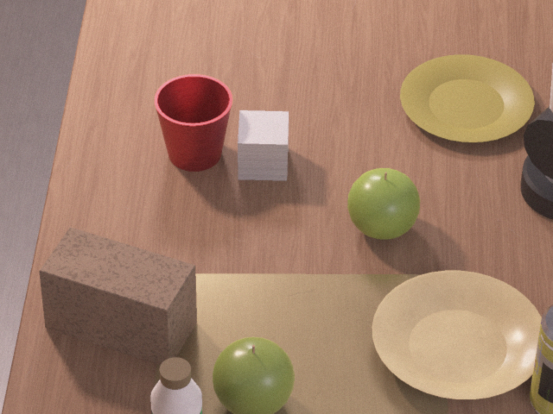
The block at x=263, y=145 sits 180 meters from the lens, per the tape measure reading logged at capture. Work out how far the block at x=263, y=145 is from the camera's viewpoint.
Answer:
180 meters can't be right. It looks like about 2.21 meters.
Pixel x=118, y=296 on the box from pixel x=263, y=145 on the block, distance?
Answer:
0.31 meters
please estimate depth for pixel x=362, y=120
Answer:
2.33 meters
